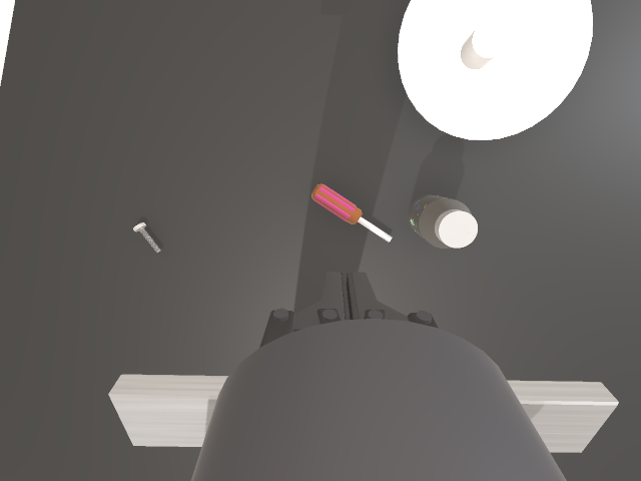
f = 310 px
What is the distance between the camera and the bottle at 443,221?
Measured from the camera, the bottle at 443,221 is 9.7 inches away.
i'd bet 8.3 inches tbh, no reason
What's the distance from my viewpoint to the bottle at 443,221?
The camera depth at the bottle at 443,221 is 9.7 inches.
